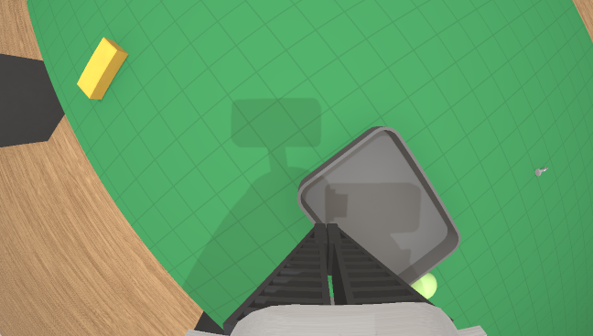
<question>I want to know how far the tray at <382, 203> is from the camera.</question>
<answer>Approximately 11 in</answer>
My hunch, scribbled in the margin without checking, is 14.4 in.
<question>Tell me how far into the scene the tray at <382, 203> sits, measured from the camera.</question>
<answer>Approximately 11 in</answer>
